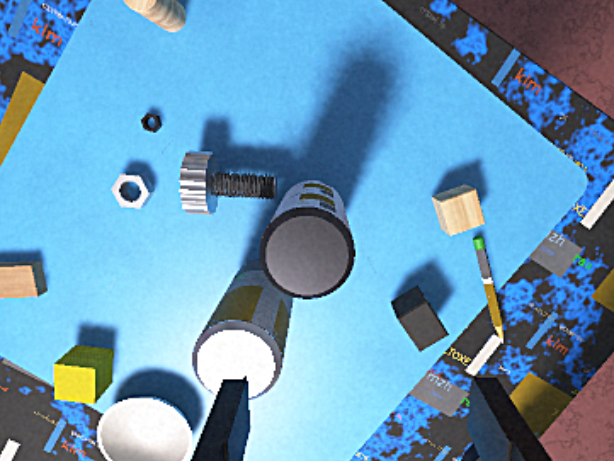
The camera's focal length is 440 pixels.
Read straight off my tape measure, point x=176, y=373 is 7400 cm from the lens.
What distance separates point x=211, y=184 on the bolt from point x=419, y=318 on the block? 19.3 cm
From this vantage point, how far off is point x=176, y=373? About 41 cm, going by the photo. Is 7400 cm a typo?
